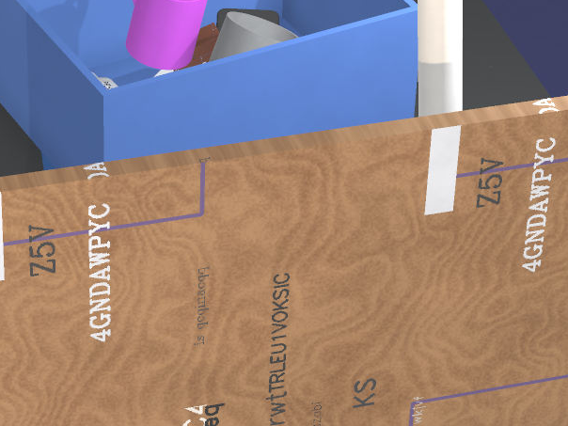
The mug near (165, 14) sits 2.77 metres from the camera.
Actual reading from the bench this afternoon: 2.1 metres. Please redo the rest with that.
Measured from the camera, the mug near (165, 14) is 2.1 metres away.
